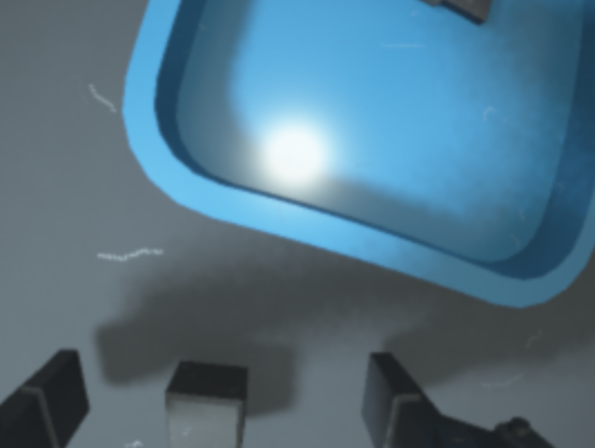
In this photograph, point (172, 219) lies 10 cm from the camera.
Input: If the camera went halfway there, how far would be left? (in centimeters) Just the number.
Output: 5
